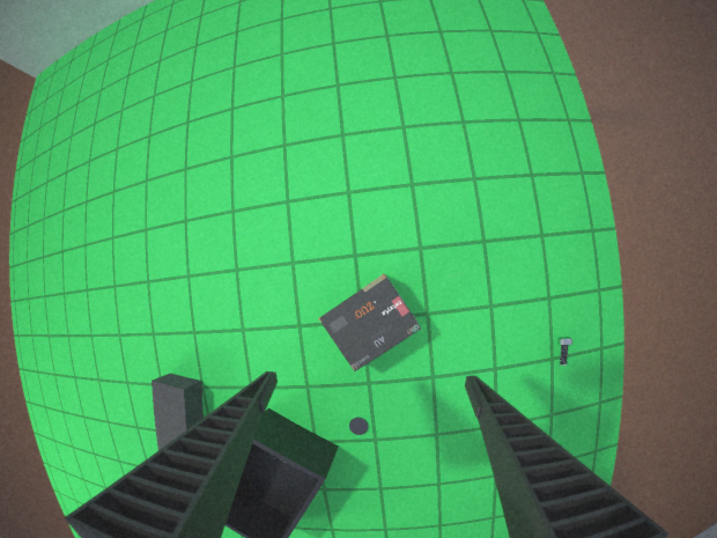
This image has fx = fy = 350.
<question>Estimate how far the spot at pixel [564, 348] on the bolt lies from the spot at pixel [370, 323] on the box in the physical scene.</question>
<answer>It comes to 0.185 m.</answer>
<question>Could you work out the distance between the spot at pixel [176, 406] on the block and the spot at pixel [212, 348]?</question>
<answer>~0.072 m</answer>
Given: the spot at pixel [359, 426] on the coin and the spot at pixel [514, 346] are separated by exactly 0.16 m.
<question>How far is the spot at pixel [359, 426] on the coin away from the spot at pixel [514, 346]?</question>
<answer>Using the given value, 0.16 m.</answer>
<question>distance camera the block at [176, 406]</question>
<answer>The depth is 0.288 m.</answer>
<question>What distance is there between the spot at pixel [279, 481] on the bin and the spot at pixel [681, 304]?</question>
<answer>I get 1.405 m.</answer>
